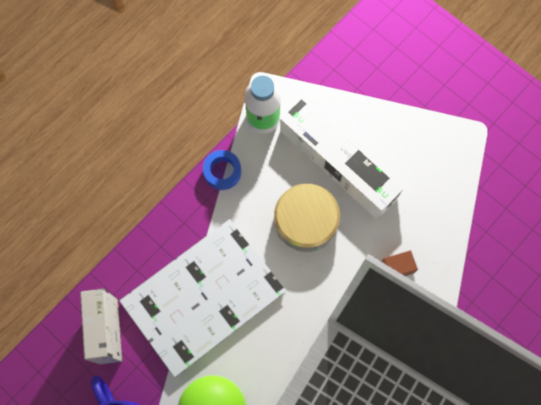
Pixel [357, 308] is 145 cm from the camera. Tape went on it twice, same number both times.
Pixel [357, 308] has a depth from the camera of 145 cm.
